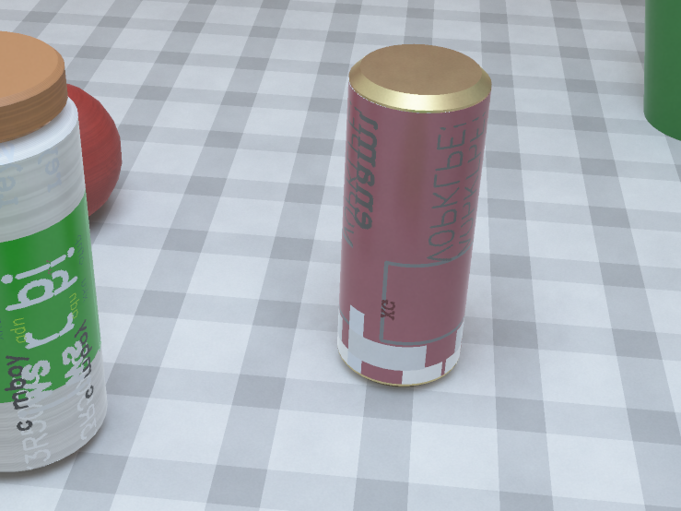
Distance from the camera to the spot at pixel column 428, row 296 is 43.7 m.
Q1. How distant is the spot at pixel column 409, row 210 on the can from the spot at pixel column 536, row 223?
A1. About 18cm, straight-line.

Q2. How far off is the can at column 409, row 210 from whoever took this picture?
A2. It's 41.3cm away.

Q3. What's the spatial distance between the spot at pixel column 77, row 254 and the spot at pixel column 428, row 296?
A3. About 13.7cm, straight-line.

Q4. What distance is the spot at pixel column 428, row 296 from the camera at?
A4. Roughly 43.7cm. The 43.7 m figure must have the wrong number or unit.

